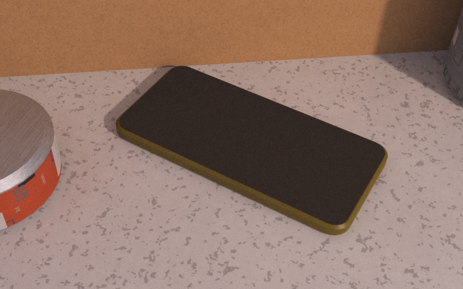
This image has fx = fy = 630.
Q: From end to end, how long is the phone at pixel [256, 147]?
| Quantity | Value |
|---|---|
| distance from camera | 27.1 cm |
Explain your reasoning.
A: Distance = 27.1 cm (from the question)
Edge pixels: (145, 92), (367, 196)
Apparent size = sqrt((367 - 145)**2 + (196 - 92)**2) = 245 px
Actual size = distance * apparent size / focal length = 27.1 * 245 / 630 = 10.5 cm
